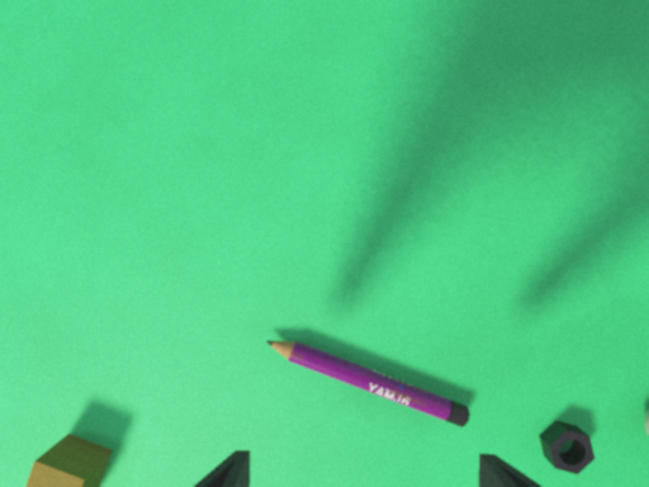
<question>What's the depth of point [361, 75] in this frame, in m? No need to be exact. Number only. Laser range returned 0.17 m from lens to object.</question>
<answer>0.17</answer>
